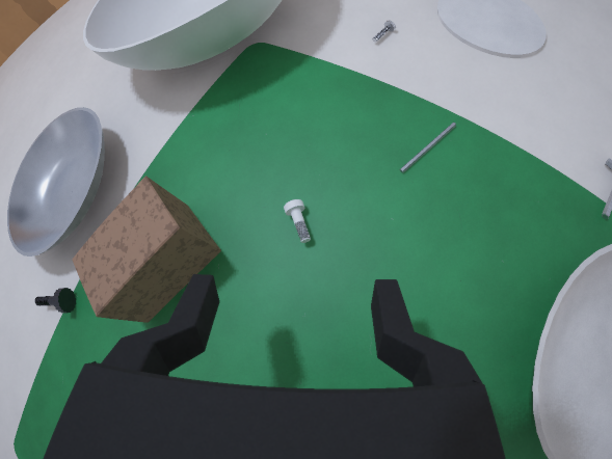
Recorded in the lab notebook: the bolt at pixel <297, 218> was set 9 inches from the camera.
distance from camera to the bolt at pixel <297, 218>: 9 inches.
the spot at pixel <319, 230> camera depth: 9 inches.
